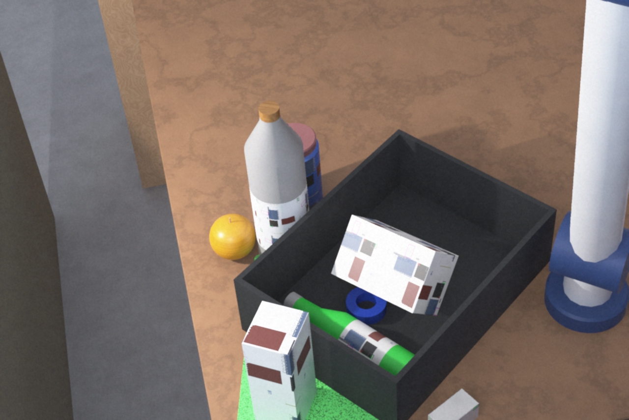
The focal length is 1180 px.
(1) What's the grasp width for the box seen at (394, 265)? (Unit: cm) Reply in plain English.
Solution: Edge to edge, the box seen at (394, 265) spans 10 cm.
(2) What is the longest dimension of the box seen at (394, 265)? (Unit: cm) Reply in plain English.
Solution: The span of the box seen at (394, 265) along its longest direction is 18 cm.
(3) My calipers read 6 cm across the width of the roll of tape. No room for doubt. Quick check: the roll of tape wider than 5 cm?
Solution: yes
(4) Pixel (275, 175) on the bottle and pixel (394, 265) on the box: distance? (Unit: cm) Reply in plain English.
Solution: The 3D distance between pixel (275, 175) on the bottle and pixel (394, 265) on the box comes to 21 cm.
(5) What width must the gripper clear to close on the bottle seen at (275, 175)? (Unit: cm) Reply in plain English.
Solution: The bottle seen at (275, 175) has a width of 8 cm.
